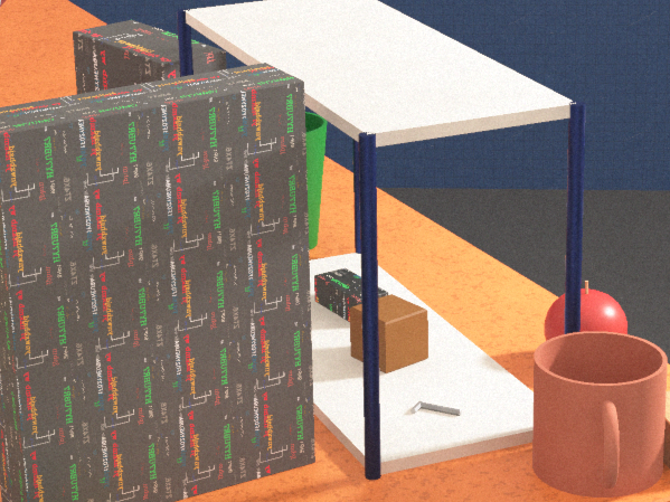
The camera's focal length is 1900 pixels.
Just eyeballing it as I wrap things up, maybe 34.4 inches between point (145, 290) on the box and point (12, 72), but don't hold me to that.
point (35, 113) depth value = 45.8 inches.
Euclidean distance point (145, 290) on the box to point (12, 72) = 44.9 inches.
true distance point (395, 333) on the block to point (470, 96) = 8.7 inches.
